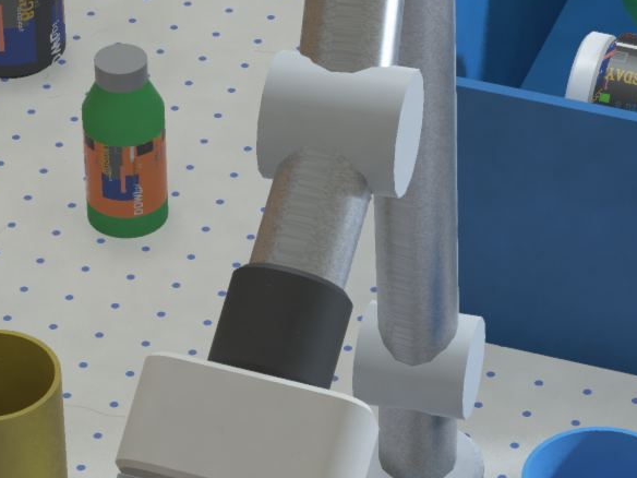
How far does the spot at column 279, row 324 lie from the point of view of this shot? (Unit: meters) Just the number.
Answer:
1.48
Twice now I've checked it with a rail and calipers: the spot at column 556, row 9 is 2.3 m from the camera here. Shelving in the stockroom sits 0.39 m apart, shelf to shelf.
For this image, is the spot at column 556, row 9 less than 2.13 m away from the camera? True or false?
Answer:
False.
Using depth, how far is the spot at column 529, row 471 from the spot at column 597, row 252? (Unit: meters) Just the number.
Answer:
0.18
